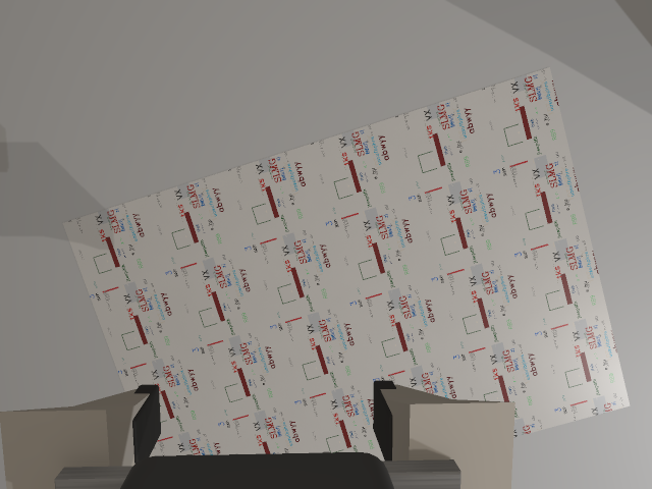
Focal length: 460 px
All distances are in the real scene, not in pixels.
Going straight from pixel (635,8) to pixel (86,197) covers 13 in.
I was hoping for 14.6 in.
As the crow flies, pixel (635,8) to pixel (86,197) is 13 in.
